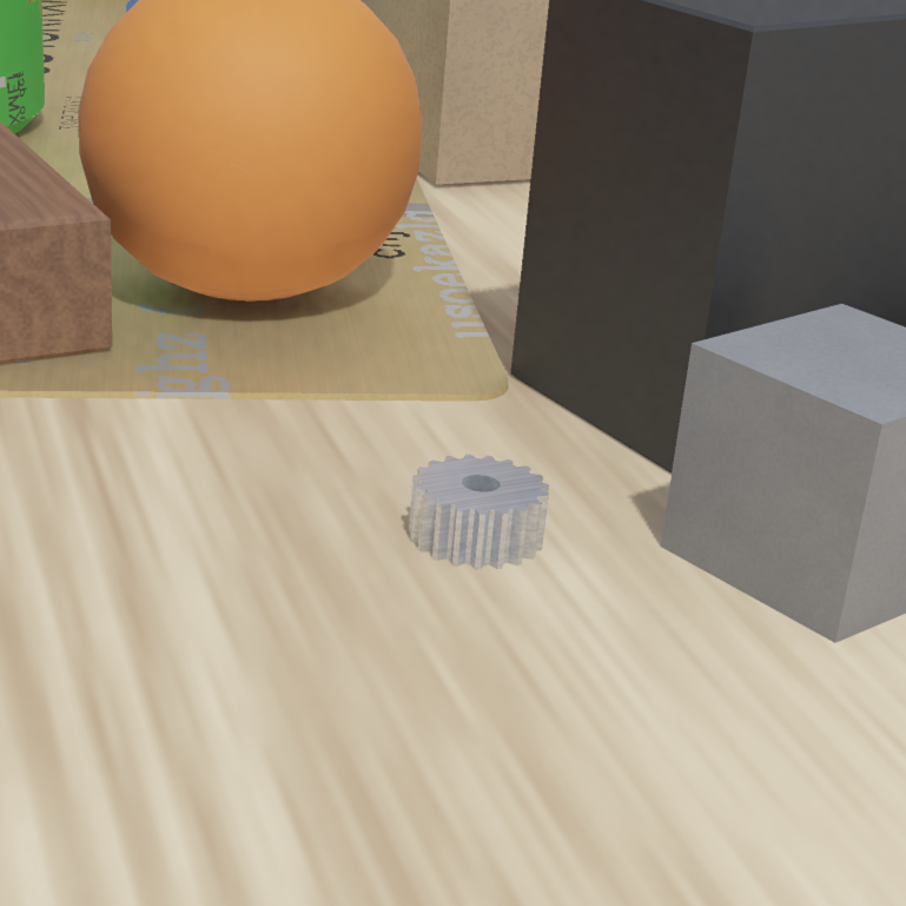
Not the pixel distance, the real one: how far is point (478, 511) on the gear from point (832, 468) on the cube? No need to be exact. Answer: 6 centimeters
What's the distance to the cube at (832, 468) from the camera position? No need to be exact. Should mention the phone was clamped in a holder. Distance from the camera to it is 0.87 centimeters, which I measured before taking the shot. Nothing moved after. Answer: 0.87 centimeters can't be right. It looks like about 27 centimeters.
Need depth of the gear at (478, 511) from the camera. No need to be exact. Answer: 30 centimeters
